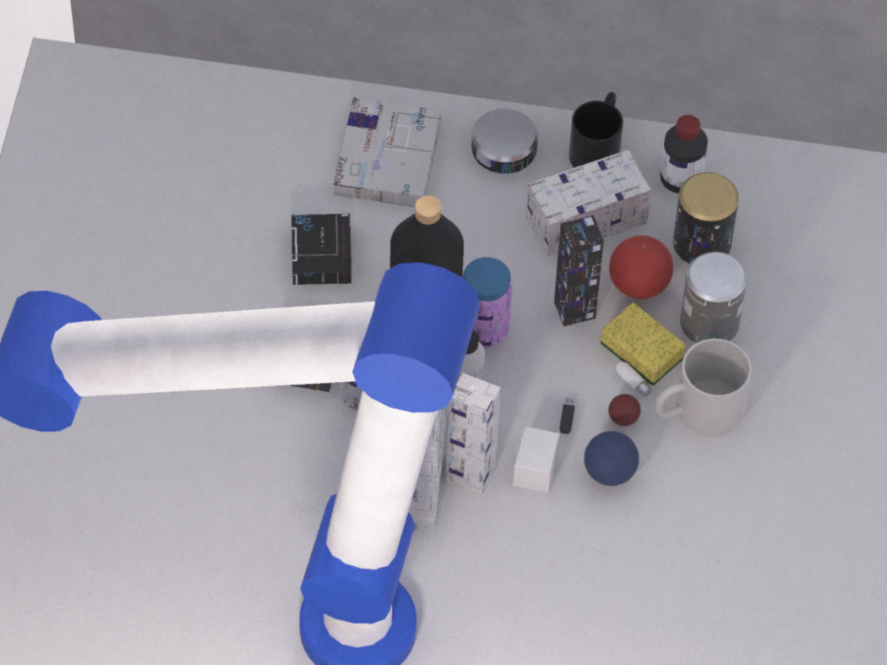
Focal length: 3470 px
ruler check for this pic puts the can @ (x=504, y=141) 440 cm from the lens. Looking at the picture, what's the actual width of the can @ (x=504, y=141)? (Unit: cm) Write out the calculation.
Distance from the camera: about 440.0 cm (given)
Edge pixels: (471, 141), (537, 141)
Apparent size = 537 - 471 = 66 px
Physical size = distance from the camera * apparent size / focal length = 440.0 * 66 / 3470 = 8.4 cm
